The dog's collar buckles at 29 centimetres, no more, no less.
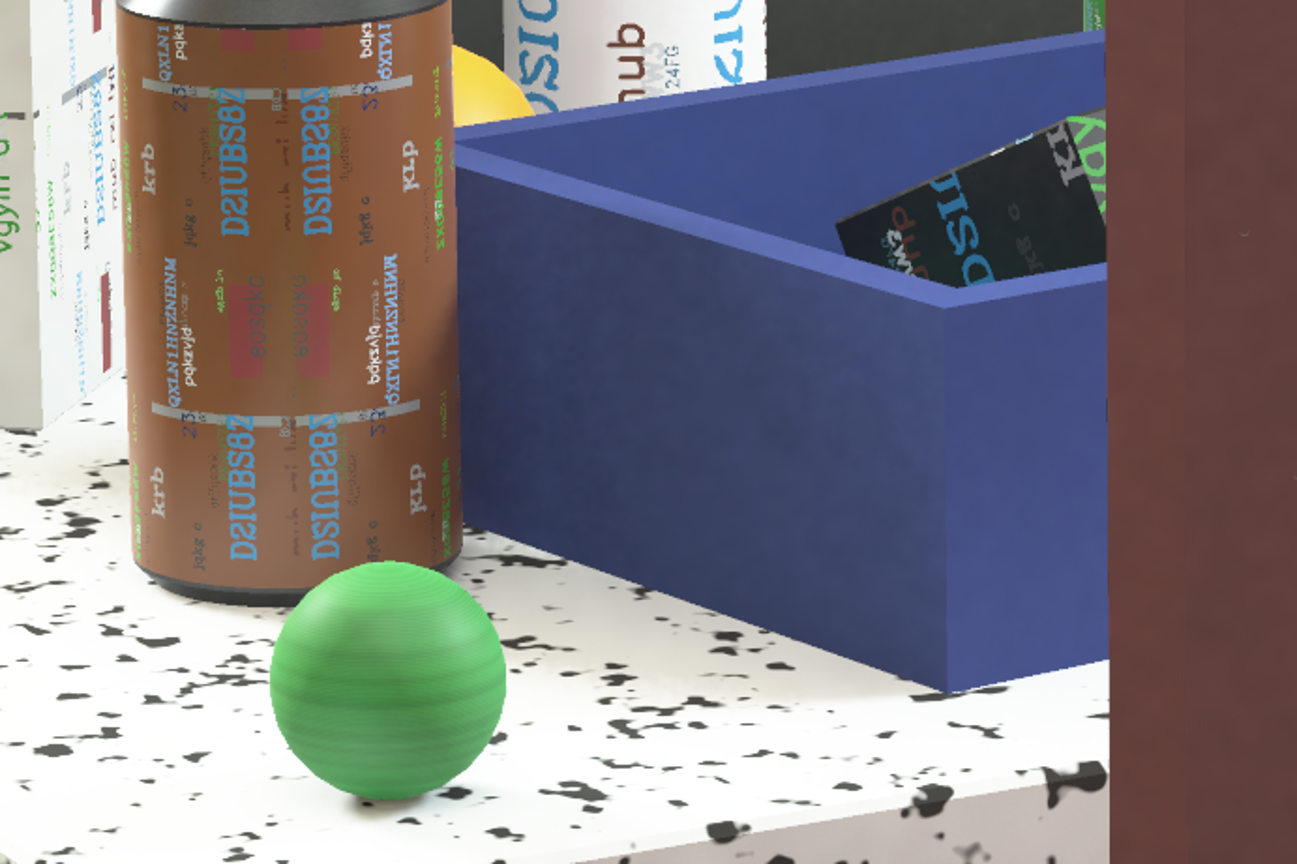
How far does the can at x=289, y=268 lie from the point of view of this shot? Around 156 centimetres
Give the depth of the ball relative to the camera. Around 143 centimetres
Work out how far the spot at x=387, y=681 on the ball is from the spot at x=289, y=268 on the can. Around 16 centimetres
